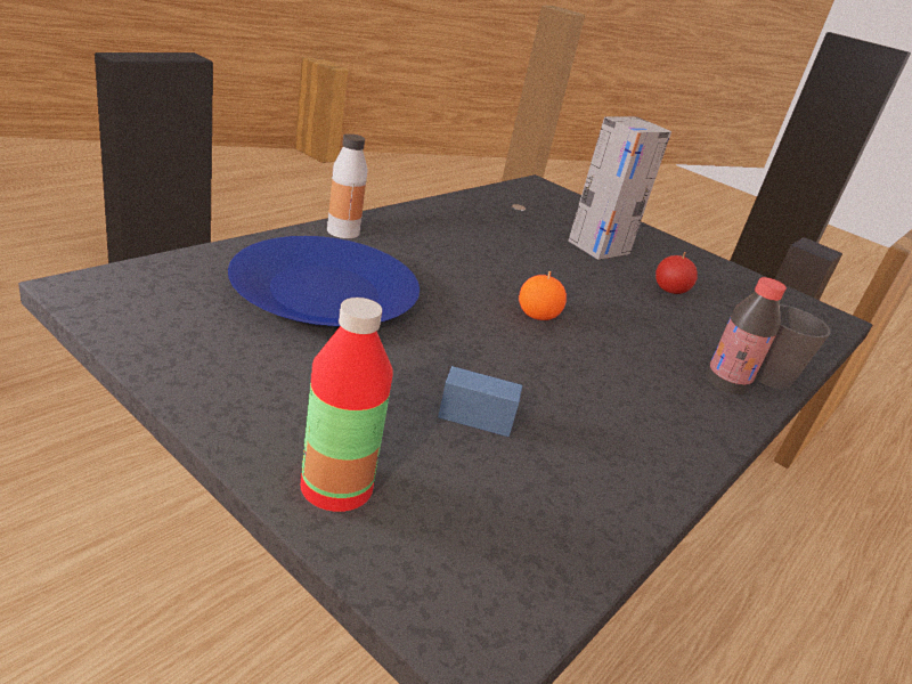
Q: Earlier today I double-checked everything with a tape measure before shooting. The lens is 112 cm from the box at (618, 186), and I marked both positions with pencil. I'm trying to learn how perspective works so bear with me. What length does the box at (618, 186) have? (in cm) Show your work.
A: Depth = 112.0 cm (given)
Opposite edges: (592, 256), (639, 119)
Apparent span = √((639 − 592)² + (256 − 119)²) = 145 px
Focal length ≈ 720 px
Real span = depth × apparent span / focal length = 112.0 × 145 / 720 = 22.6 cm
